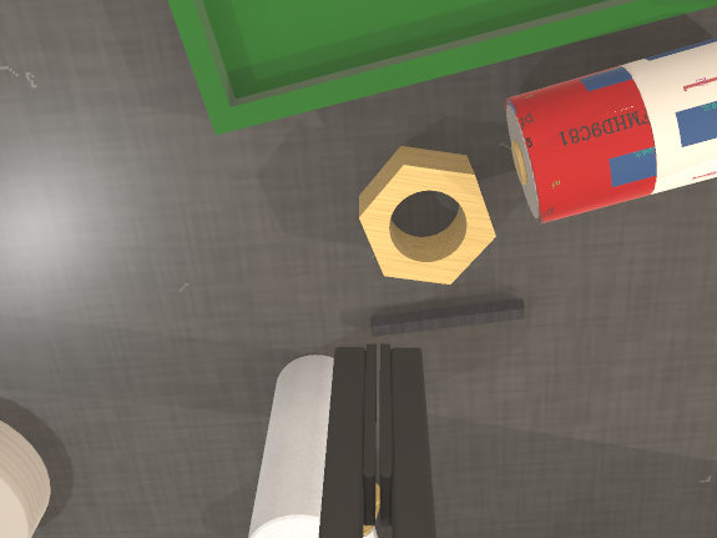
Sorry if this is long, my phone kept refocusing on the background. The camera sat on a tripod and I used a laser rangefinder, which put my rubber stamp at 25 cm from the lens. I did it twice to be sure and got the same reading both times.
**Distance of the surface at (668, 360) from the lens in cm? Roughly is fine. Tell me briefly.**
That's 23 cm.

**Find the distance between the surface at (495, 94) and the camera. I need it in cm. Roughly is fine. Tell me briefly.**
Depth: 20 cm.

